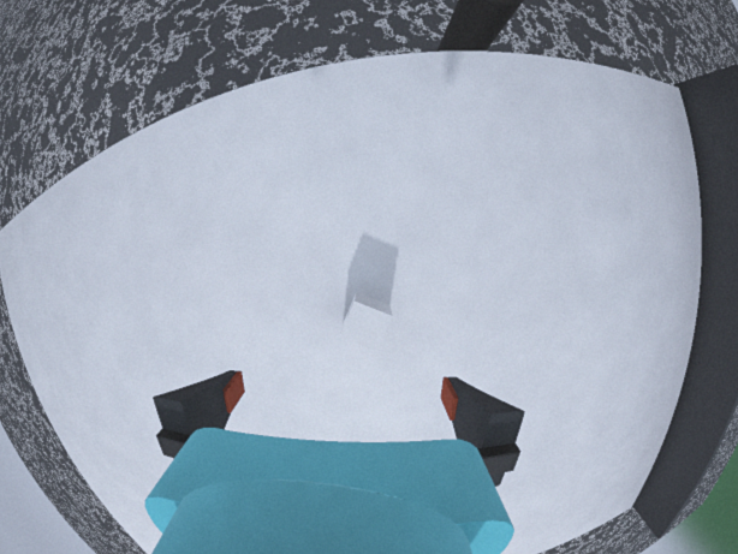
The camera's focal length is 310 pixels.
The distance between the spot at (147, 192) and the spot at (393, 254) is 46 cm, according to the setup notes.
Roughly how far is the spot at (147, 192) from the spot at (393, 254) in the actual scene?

46 cm

